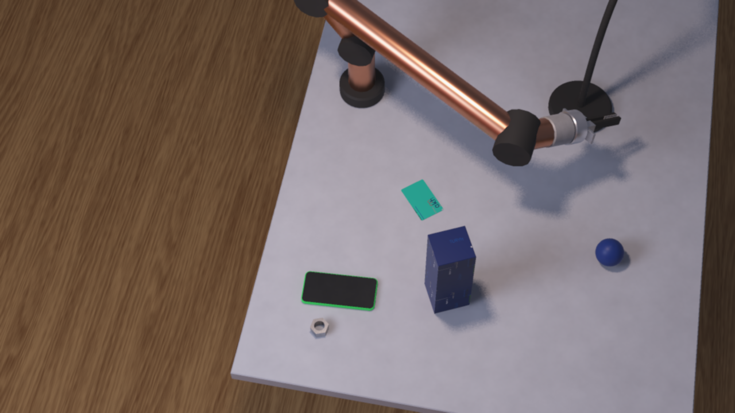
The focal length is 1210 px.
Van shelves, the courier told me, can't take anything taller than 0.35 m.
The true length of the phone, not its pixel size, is 0.15 m.
